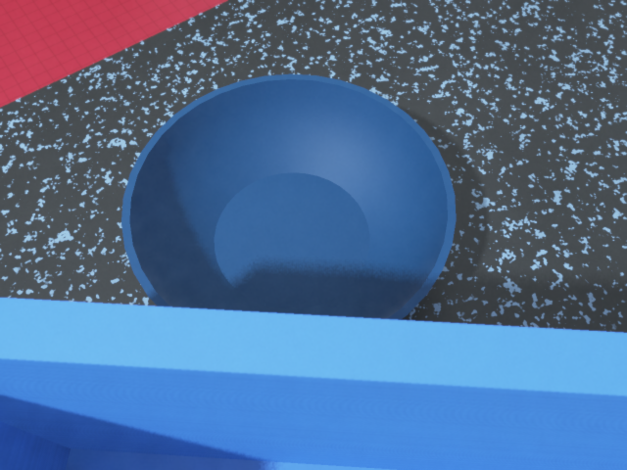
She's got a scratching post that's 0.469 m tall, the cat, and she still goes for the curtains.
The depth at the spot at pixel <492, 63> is 0.292 m.
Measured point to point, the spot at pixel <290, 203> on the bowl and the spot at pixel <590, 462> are 0.147 m apart.
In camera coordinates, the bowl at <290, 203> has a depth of 0.245 m.
